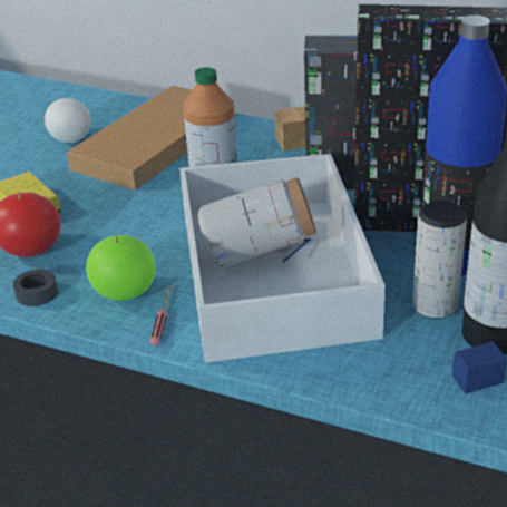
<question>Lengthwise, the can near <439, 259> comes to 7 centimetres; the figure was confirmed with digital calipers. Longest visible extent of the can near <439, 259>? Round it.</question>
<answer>7 centimetres</answer>
